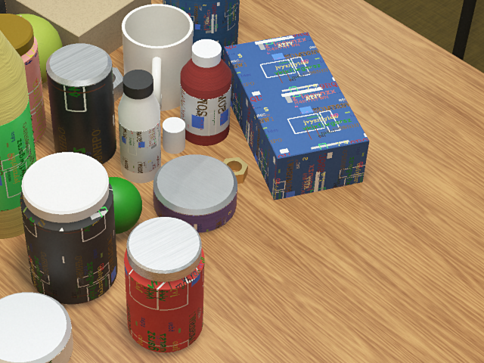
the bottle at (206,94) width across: 5.3 cm.
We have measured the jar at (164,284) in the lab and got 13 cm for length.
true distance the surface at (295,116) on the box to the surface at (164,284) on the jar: 29.6 cm.
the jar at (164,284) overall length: 13 cm.
